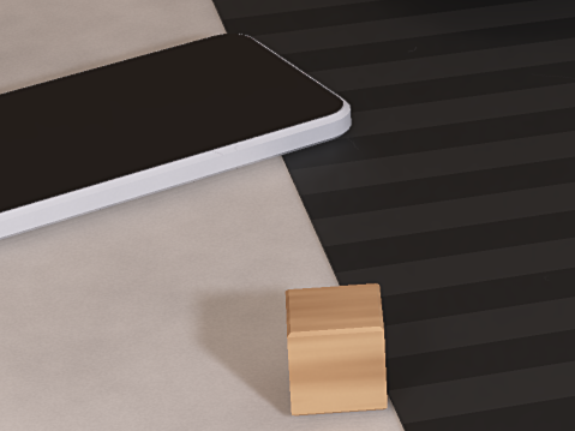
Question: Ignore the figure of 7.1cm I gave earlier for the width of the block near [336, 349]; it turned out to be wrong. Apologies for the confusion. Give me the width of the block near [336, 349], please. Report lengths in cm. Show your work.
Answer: Distance ≈ 76.7 cm
Opposite edges: (289, 352), (385, 346)
Span in pixels = √((385 - 289)² + (352 - 346)²) = 96 px
Focal length ≈ 3060 px
Actual span = distance · span in pixels / focal length = 76.7 · 96 / 3060 = 2.4 cm
